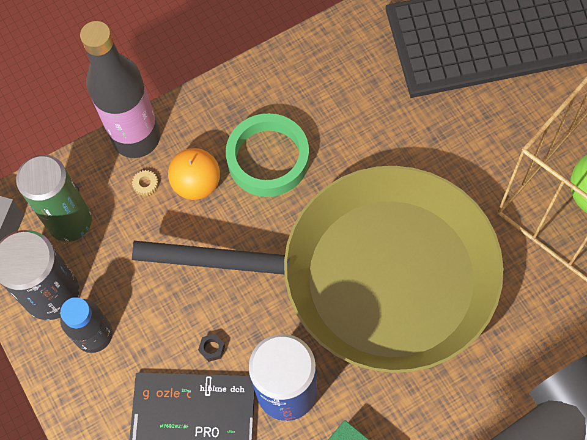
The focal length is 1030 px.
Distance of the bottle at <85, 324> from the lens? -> 108 centimeters
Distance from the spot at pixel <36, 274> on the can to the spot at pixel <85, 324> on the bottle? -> 7.6 centimeters
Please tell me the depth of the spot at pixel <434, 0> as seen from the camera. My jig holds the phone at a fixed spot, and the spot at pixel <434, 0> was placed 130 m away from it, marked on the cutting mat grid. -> 130 m can't be right. It looks like about 128.2 centimeters.
